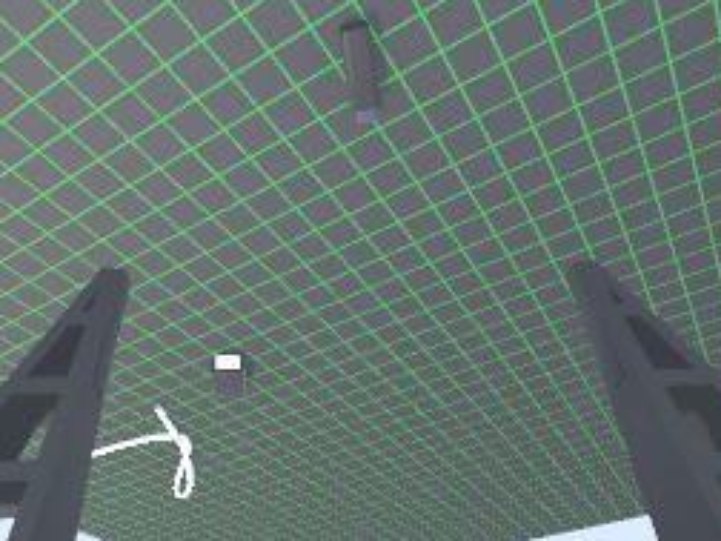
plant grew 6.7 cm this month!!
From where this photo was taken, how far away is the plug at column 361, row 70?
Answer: Approximately 21 cm
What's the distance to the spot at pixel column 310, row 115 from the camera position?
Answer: Approximately 23 cm
